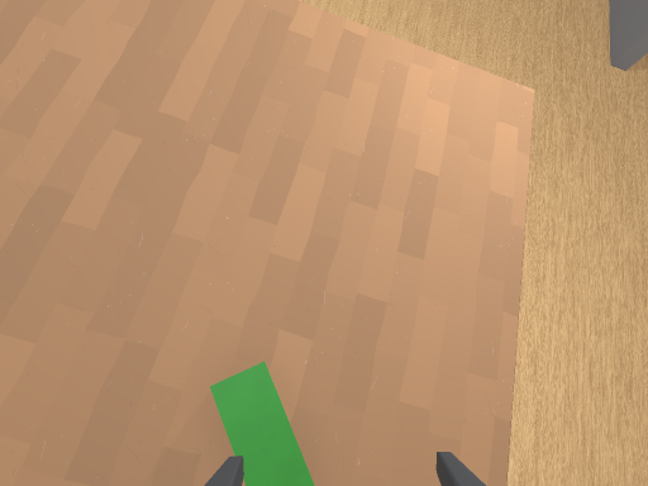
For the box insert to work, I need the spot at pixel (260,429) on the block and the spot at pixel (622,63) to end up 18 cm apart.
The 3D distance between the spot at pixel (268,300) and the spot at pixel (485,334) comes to 25 cm.
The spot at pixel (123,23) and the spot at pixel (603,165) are 208 cm apart.
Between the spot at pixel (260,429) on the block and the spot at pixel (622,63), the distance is 264 cm.
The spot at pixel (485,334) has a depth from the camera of 46 cm.
